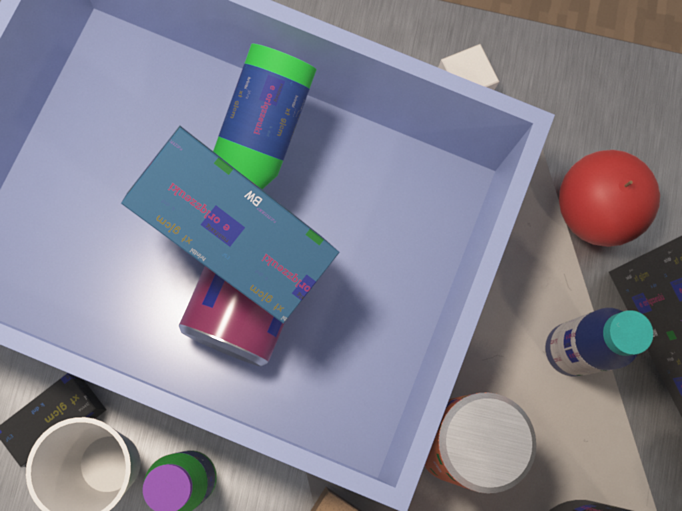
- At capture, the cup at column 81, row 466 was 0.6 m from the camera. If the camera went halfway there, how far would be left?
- That would be 0.3 m.
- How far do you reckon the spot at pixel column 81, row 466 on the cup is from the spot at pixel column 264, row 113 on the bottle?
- It comes to 0.281 m.
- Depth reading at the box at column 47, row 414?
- That's 0.573 m.
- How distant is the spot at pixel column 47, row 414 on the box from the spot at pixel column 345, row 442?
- I get 0.208 m.
